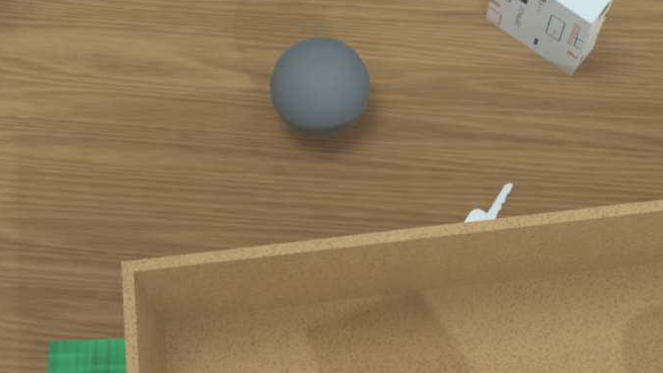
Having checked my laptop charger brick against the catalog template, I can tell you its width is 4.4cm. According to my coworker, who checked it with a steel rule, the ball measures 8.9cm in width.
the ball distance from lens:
107.3cm
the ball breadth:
8.9cm
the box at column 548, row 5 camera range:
109.8cm
